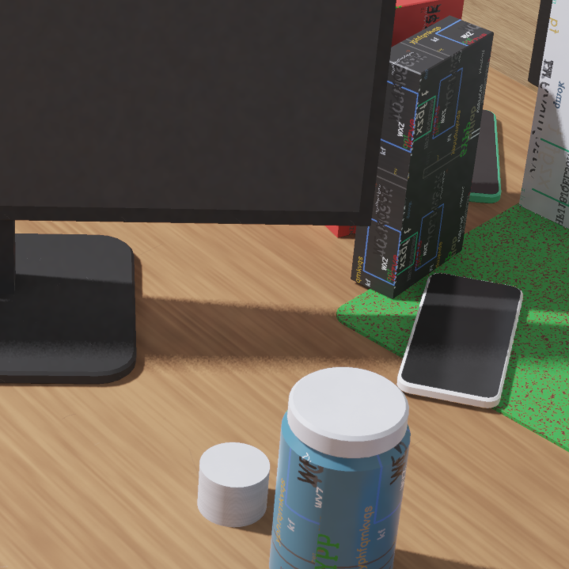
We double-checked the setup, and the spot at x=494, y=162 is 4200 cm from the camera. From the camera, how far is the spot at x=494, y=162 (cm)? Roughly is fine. About 146 cm, going by the photo. Is 4200 cm a typo?
